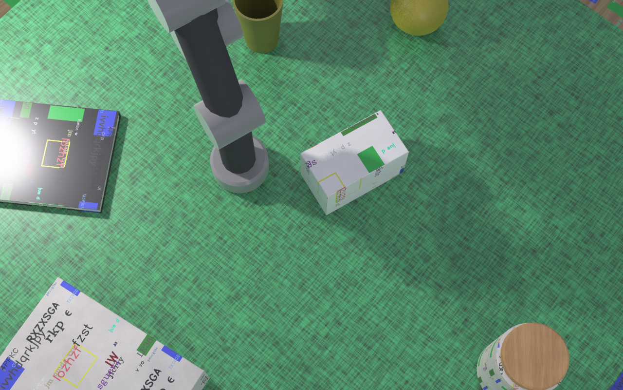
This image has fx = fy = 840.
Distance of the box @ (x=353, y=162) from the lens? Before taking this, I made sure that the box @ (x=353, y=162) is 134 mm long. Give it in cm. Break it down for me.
Real size = 13.4 cm, as given
Endpoints: (308, 187), (398, 136)
Size in pixels = sqrt((398 - 308)^2 + (187 - 136)^2) = 103 px
Depth = focal length * real size / size in pixels = 840 * 13.4 / 103 = 109.3 cm
